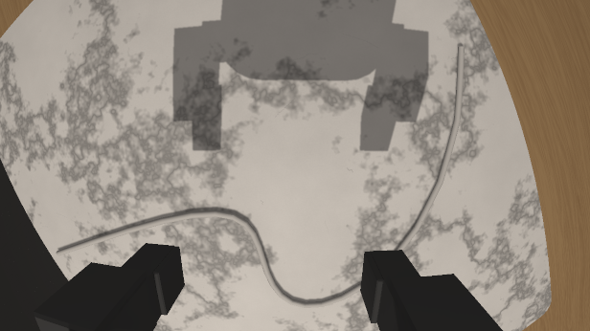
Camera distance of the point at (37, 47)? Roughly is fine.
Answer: It's about 17 cm away.
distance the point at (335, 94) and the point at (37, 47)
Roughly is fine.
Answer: roughly 22 cm
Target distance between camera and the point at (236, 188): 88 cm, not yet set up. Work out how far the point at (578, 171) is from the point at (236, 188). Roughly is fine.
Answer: Around 28 cm.
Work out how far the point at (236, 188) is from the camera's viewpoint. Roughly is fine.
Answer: Depth: 19 cm.
